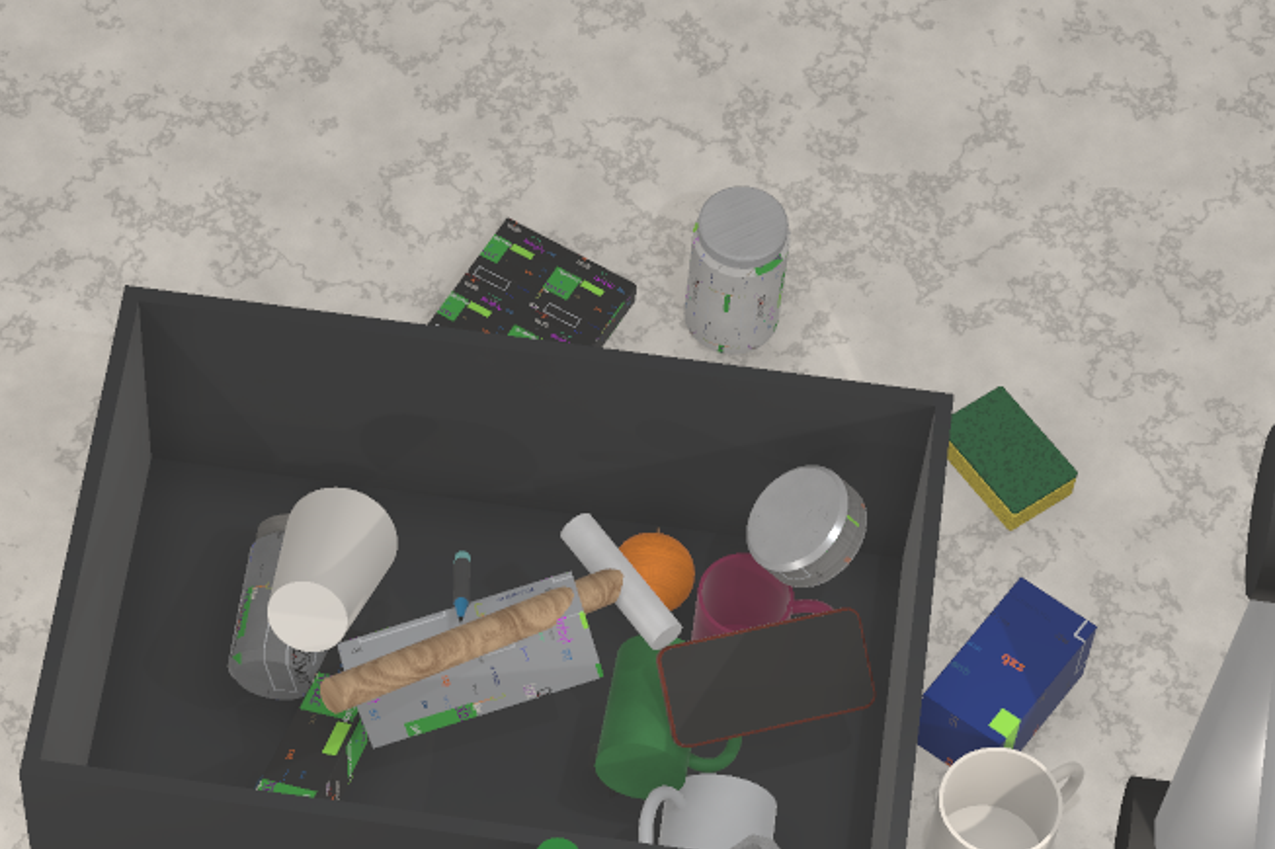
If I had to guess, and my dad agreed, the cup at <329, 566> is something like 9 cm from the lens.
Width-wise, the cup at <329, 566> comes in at 7 cm.
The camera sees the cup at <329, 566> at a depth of 311 cm.
